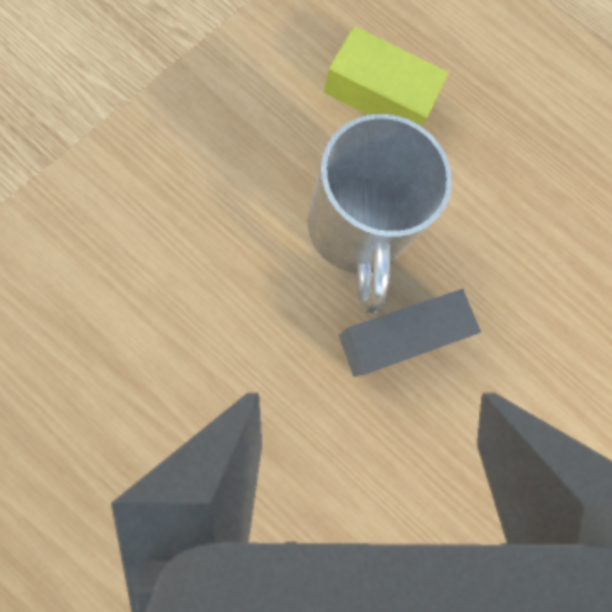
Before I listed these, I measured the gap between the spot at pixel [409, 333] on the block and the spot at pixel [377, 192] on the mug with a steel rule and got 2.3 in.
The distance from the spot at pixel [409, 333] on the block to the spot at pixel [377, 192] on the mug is 2.3 in.
